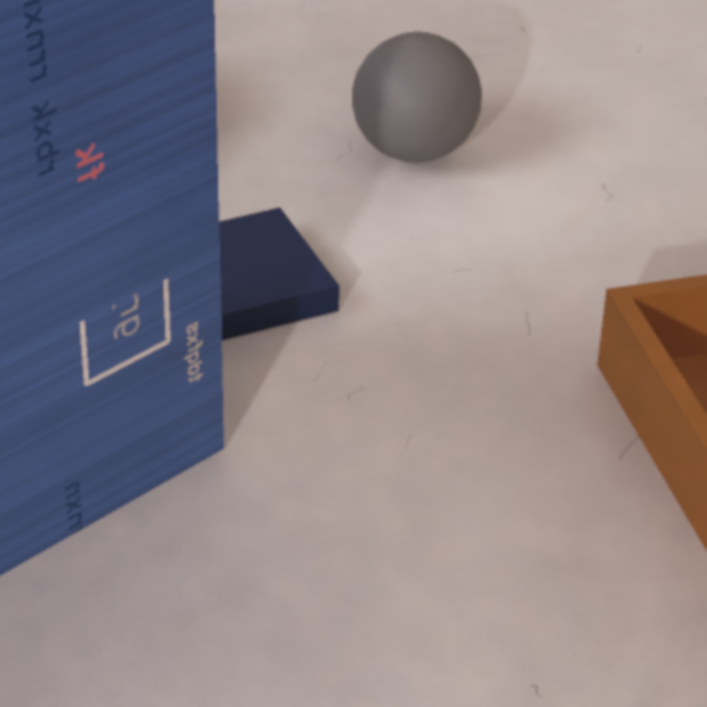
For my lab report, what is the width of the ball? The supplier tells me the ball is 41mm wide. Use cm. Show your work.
Actual span ≈ 4.1 cm (from the question)
No estimate is needed, so the answer is 4.1 cm.
